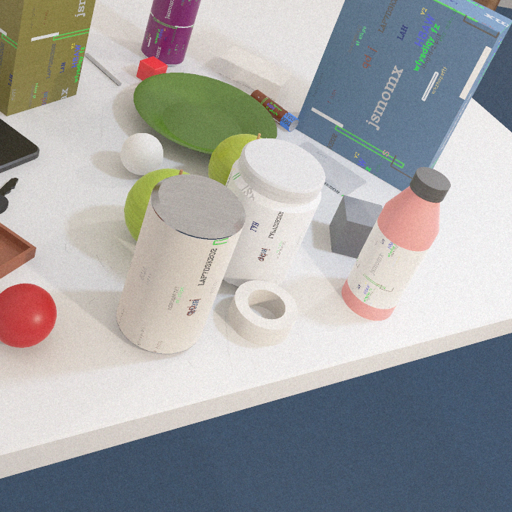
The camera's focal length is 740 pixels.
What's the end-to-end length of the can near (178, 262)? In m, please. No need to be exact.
0.13 metres.
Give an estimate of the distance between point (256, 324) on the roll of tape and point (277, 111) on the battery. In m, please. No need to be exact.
0.35 metres.
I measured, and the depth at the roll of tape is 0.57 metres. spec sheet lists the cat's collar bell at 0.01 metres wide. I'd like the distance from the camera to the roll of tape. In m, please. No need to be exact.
0.57 metres.
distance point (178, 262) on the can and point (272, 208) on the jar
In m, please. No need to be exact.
0.11 metres.
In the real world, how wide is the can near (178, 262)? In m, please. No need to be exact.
0.06 metres.
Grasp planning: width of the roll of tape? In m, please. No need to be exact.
0.05 metres.
